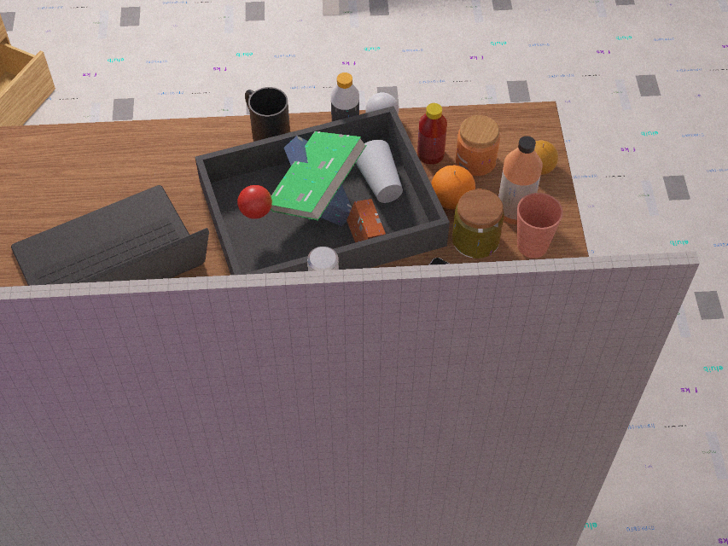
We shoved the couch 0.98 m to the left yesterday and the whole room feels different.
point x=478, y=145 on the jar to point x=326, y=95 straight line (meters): 1.26
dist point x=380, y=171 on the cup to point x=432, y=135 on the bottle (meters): 0.12
